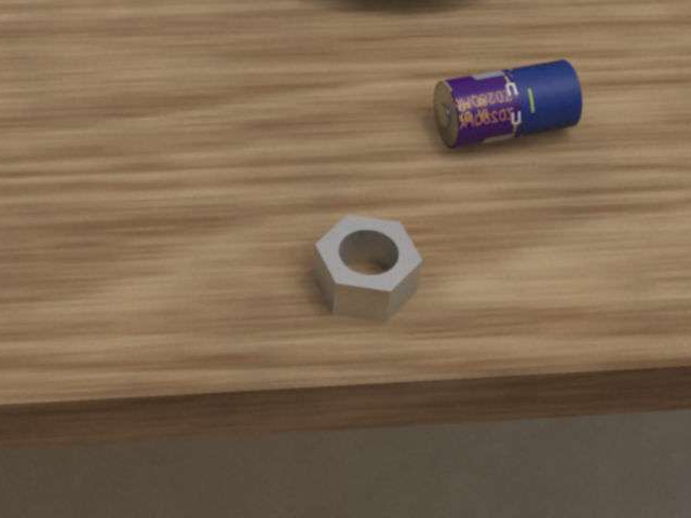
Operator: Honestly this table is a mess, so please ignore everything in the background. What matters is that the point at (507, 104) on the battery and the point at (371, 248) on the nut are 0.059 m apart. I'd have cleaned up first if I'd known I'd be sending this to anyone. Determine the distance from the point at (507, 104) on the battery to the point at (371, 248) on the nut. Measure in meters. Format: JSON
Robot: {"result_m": 0.059}
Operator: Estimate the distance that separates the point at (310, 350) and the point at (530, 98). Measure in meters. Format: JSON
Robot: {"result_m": 0.098}
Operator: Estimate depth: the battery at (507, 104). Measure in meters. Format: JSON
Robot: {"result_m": 0.455}
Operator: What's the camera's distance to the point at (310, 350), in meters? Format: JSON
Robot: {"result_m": 0.415}
